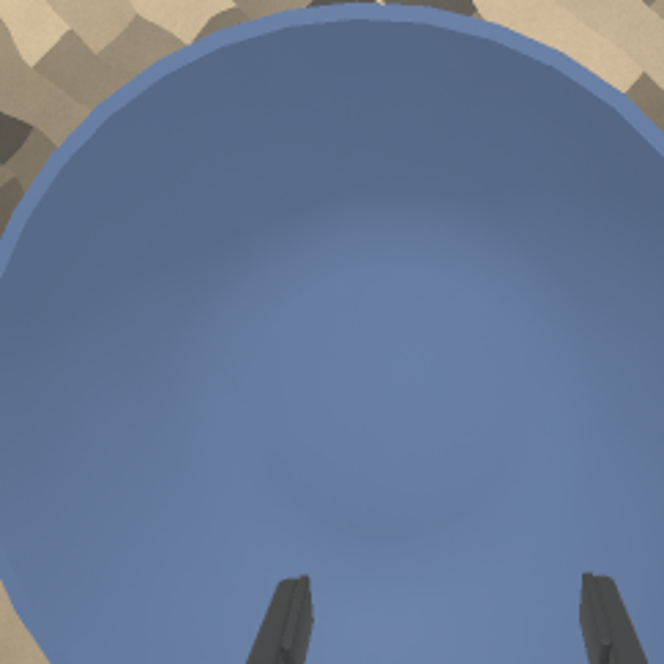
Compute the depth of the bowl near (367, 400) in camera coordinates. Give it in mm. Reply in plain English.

Estimated at 169 mm.

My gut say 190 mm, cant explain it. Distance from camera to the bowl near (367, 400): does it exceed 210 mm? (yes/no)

no

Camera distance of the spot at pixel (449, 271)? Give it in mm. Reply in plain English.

It's about 166 mm away.

